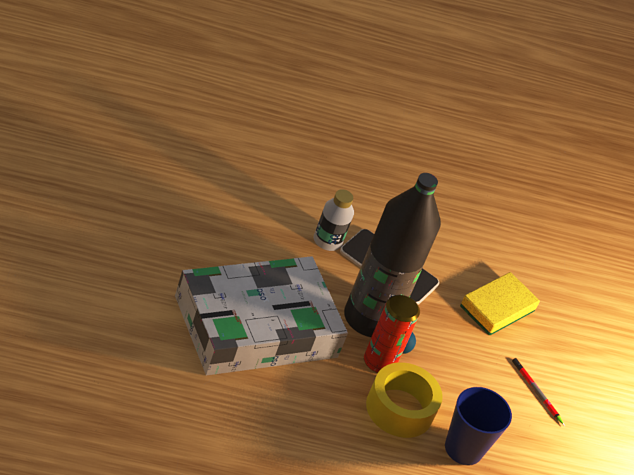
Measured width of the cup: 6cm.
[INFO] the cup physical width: 6cm
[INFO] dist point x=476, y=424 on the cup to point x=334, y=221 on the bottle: 32cm
